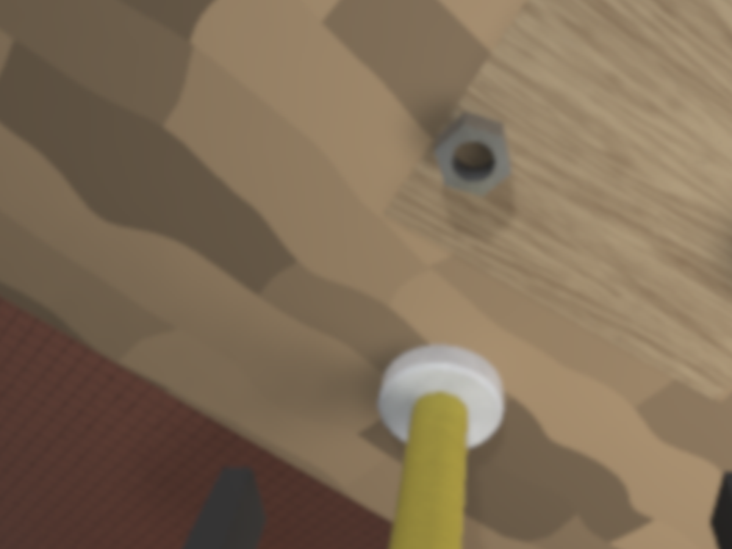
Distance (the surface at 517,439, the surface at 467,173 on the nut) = 0.24 metres
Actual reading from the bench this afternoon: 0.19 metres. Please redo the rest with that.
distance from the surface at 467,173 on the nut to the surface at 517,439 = 0.19 metres
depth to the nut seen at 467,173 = 0.309 metres
